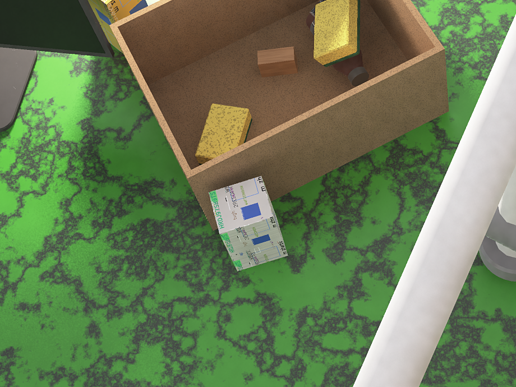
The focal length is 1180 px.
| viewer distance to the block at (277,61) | 1.84 m |
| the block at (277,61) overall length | 0.06 m |
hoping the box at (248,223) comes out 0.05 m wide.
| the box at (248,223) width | 0.08 m |
